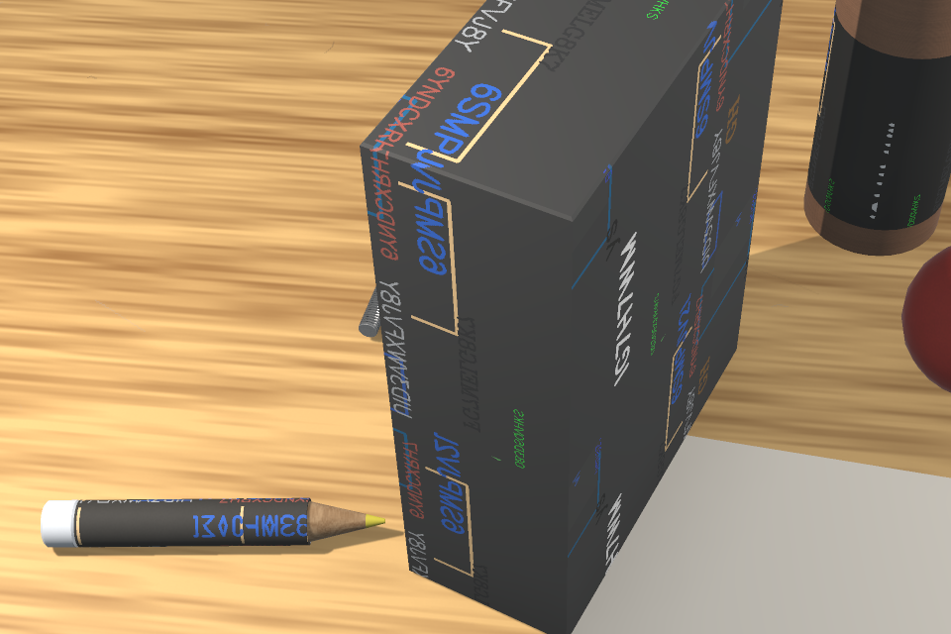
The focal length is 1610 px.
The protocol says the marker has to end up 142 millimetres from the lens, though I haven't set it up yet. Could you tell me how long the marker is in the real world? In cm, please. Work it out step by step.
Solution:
Distance: about 56.6 cm
Edge pixels: (41, 523), (384, 520)
Size in the image = sqrt((384 - 41)^2 + (523 - 520)^2) = 343 px
True size = distance * size in the image / focal length = 56.6 * 343 / 1610 = 12.1 cm
